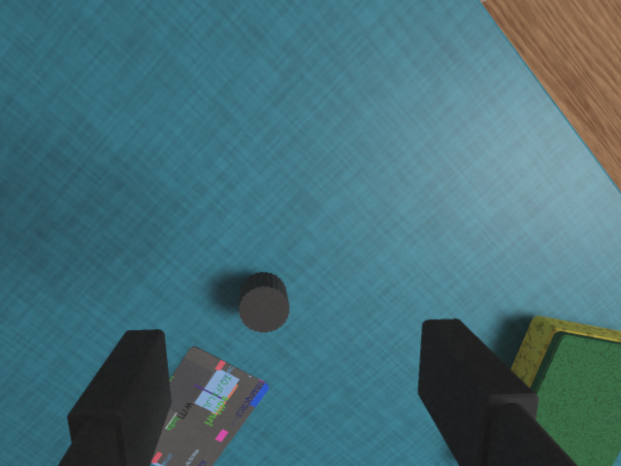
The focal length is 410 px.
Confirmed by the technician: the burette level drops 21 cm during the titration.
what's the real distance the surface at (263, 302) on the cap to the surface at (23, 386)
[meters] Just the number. 0.153
